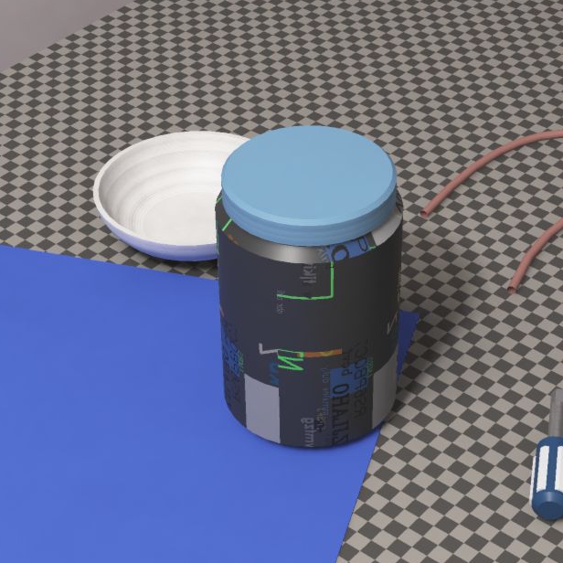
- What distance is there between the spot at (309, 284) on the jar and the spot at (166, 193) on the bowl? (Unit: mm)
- approximately 252 millimeters
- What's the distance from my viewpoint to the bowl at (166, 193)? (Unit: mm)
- approximately 953 millimeters
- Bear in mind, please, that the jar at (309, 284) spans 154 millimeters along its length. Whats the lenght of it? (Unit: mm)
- 154 millimeters
